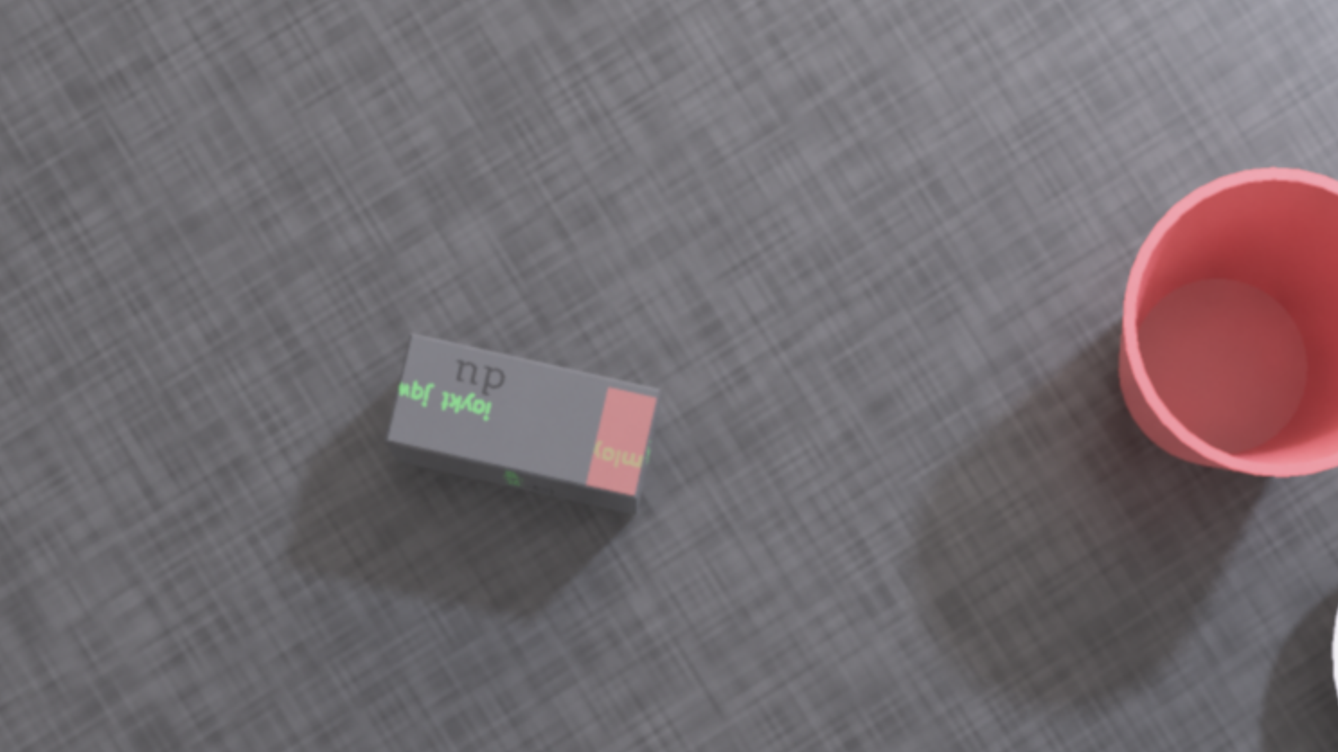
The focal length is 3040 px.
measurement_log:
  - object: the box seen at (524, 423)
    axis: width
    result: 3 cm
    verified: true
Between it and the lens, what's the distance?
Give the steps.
Physical span ≈ 3.0 cm (as stated)
Endpoints: (509, 484), (536, 361)
Span in the image = √((536 − 509)² + (484 − 361)²) = 126 px
Depth = focal length × physical span / span in the image = 3040 × 3.0 / 126 = 72.4 cm
